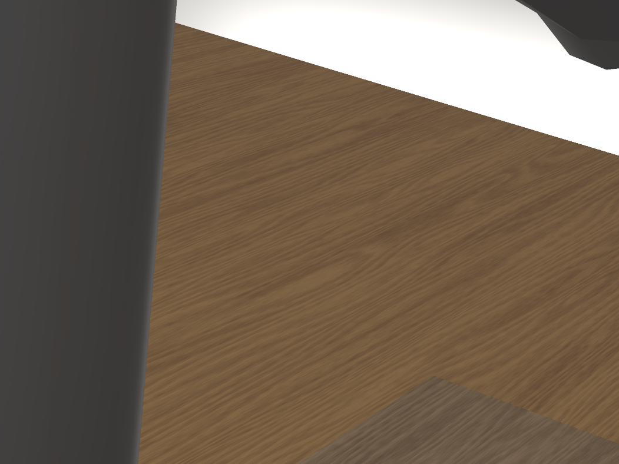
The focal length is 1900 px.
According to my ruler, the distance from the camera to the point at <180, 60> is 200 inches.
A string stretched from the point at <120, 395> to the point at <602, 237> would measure 145.5 inches.
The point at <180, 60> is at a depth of 200 inches.
